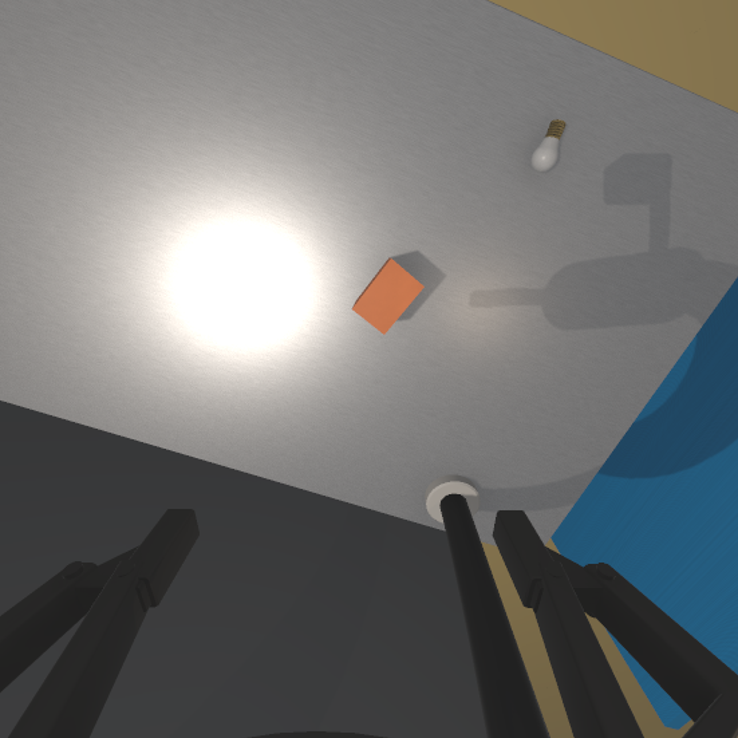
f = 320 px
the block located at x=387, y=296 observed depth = 37.4 cm
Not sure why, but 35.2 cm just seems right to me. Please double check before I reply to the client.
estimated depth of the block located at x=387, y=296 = 37.4 cm
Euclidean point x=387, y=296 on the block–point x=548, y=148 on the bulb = 24.1 cm
